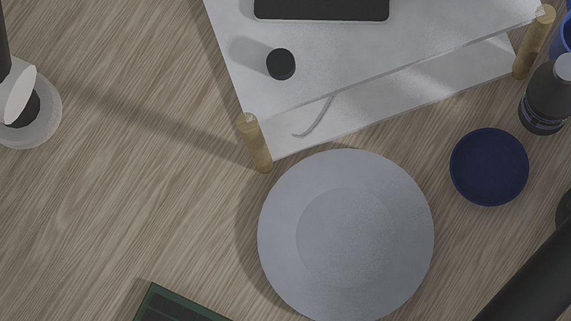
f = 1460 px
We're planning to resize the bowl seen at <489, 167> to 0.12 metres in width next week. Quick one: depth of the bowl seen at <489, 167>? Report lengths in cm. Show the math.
Physical size ≈ 9.2 cm
Edges: (449, 167), (528, 167)
Apparent size = 528 − 449 = 79 px
Depth = focal length × physical size / apparent size = 1460 × 9.2 / 79 = 170.0 cm
